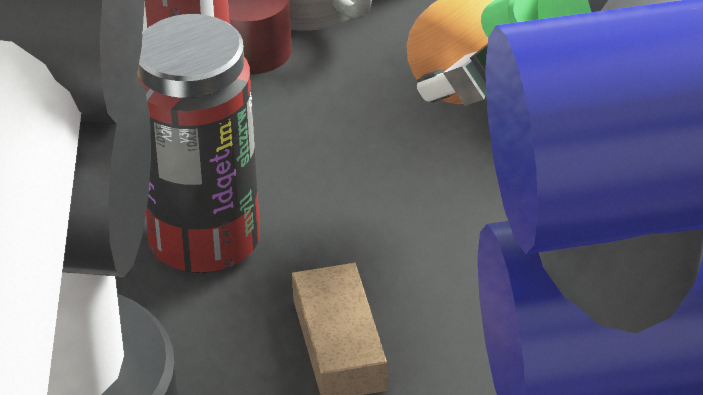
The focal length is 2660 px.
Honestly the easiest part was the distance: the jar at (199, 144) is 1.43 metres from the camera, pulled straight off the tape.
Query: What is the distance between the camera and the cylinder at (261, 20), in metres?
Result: It's 1.61 metres away.
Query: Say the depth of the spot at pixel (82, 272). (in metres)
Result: The depth is 1.3 metres.
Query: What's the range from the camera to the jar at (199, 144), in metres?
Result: Using the given value, 1.43 metres.
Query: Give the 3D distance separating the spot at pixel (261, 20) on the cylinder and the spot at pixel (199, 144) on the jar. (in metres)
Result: Straight line: 0.2 metres.
